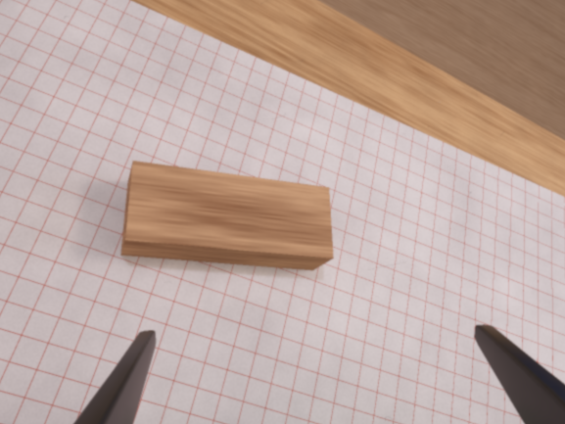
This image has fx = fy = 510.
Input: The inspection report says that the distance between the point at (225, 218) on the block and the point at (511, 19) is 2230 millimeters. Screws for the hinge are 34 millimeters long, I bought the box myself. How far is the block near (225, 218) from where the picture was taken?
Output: ~228 millimeters.
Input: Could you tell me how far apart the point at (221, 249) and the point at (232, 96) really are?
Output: ~98 millimeters.
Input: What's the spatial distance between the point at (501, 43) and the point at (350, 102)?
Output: ~1972 millimeters.
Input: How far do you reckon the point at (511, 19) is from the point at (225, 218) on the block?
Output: 2230 millimeters.
